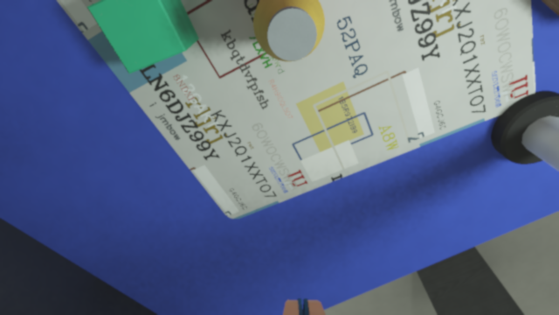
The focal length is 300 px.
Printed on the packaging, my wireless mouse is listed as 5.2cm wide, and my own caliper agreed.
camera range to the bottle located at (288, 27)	18.2cm
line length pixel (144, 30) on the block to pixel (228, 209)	25.9cm
